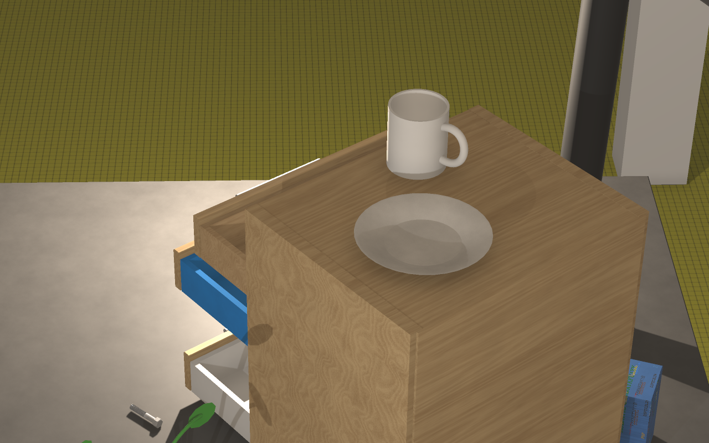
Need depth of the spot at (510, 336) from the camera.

Roughly 2.23m

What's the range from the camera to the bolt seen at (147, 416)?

Roughly 2.64m

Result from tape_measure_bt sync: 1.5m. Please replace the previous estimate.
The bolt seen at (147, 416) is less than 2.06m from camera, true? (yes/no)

Yes

